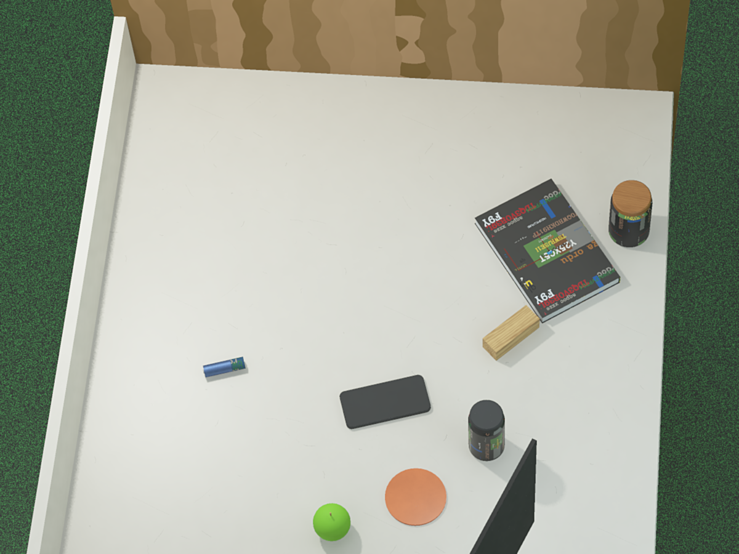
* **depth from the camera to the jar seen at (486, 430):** 417 cm
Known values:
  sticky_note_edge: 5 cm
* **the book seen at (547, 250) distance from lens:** 444 cm
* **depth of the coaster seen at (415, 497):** 425 cm
